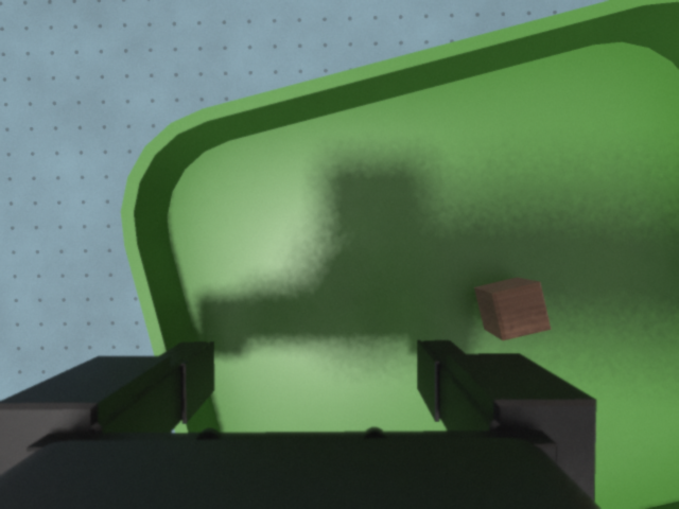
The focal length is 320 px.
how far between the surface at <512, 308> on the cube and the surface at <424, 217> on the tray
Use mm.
about 57 millimetres
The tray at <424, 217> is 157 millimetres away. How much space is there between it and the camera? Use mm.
157 millimetres
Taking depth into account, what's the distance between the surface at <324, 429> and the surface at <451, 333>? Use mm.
about 80 millimetres
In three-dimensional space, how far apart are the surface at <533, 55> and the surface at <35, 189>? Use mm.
about 249 millimetres
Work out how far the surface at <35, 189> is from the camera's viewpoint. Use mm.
about 163 millimetres
